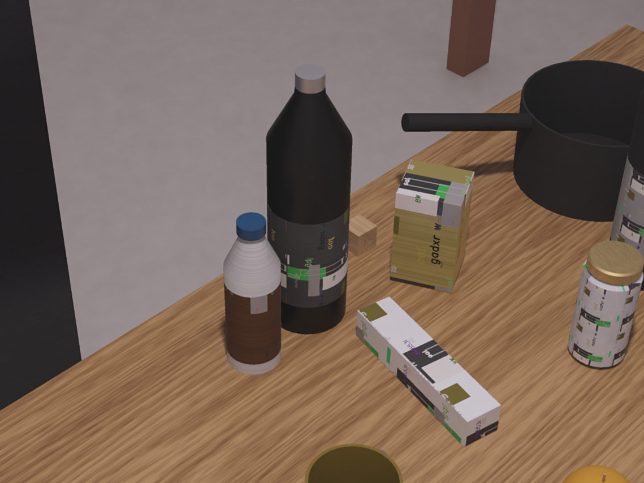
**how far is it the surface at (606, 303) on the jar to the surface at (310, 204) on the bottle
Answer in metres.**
~0.32 meters

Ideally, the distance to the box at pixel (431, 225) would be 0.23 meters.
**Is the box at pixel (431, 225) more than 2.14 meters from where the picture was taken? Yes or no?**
no

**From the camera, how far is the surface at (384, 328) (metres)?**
~1.32 meters

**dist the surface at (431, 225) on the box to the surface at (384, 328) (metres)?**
~0.13 meters

